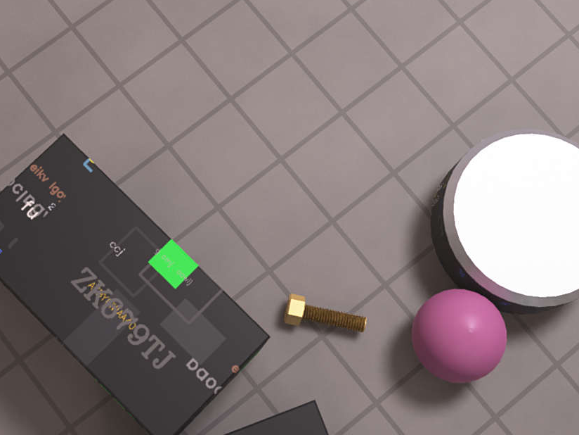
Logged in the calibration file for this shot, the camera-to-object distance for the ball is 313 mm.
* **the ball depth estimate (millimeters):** 313
